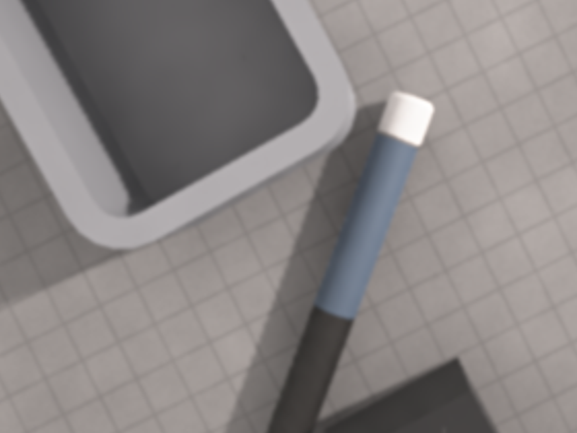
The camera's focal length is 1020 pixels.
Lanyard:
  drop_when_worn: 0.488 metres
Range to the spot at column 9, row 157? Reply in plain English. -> Depth: 0.291 metres.
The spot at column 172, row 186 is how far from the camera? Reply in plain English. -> That's 0.284 metres.
